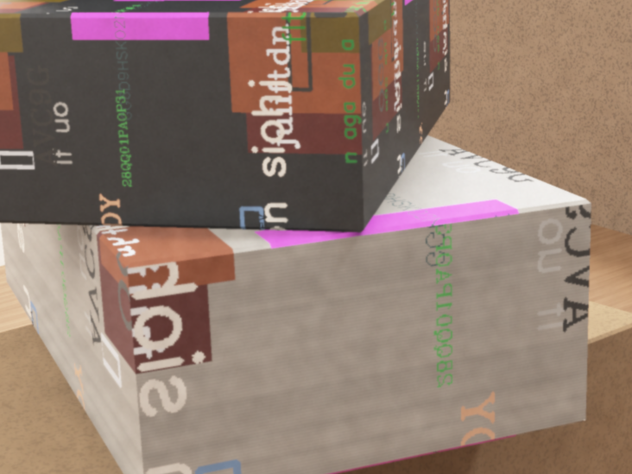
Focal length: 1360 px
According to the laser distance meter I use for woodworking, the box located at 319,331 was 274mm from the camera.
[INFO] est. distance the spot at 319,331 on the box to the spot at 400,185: 50mm
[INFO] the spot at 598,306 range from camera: 381mm
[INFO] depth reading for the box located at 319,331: 274mm
